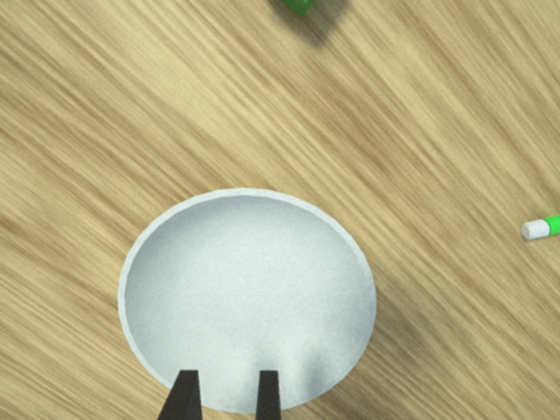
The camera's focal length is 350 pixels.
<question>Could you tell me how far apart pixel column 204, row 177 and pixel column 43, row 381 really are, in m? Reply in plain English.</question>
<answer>approx 0.156 metres</answer>
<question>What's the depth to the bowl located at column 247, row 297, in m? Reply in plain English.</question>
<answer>Somewhere near 0.182 metres.</answer>
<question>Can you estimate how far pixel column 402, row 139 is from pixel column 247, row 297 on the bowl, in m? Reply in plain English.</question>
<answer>Roughly 0.109 metres in a straight line.</answer>
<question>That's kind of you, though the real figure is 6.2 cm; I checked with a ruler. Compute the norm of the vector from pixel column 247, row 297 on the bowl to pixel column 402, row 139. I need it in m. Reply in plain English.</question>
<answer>It's 0.062 metres, as stated.</answer>
